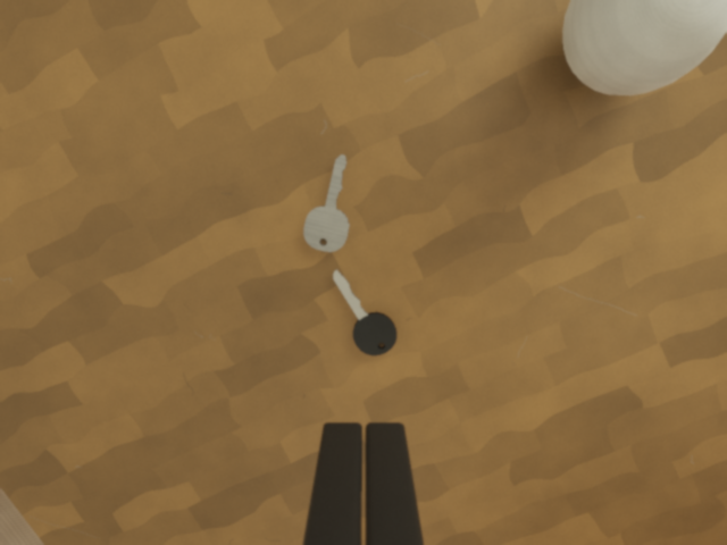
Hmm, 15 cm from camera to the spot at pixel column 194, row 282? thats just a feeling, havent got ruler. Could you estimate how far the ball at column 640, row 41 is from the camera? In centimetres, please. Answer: 13.8 cm
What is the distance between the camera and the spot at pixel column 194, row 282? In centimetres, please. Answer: 21.2 cm
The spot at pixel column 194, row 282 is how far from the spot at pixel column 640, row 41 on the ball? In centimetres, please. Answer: 22.2 cm
